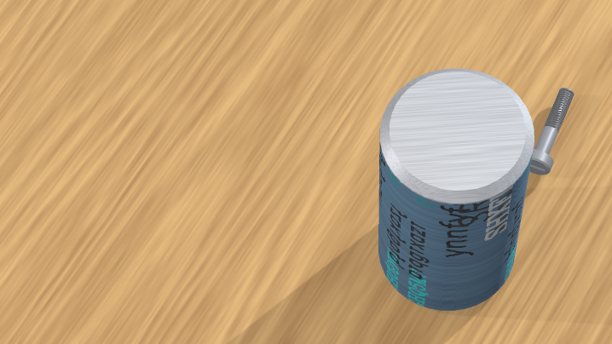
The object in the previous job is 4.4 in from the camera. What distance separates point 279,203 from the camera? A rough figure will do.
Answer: Approx. 35 in
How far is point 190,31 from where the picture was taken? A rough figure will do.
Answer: Approx. 37 in
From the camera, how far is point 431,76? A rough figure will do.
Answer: Approx. 31 in
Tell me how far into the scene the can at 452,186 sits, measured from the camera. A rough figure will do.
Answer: Approx. 30 in
